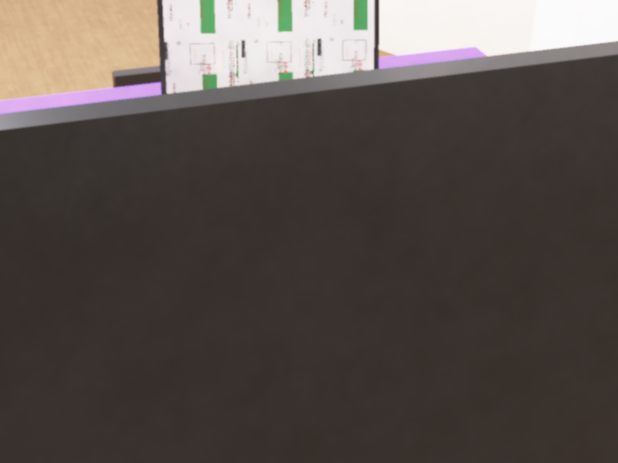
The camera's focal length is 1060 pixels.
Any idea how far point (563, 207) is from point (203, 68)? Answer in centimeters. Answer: 108.7 cm
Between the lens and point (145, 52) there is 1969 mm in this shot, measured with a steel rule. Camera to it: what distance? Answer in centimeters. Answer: 196.9 cm
